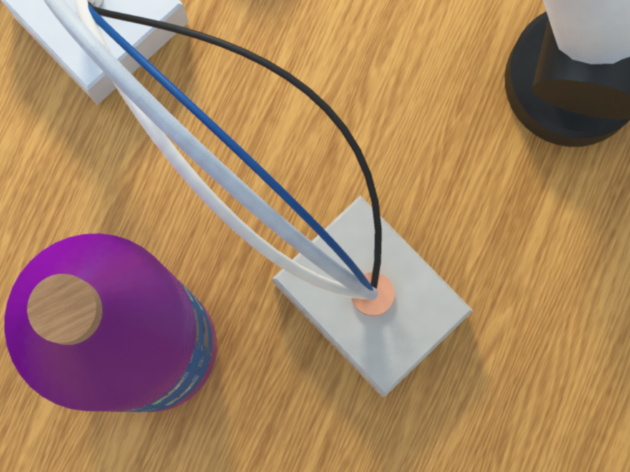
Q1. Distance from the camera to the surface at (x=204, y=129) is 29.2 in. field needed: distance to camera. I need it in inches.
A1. 29.2 in

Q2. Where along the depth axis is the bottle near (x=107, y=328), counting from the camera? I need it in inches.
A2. 19.2 in

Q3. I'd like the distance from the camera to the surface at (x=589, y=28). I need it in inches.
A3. 23.1 in

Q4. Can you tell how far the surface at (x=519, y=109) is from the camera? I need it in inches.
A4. 28.5 in

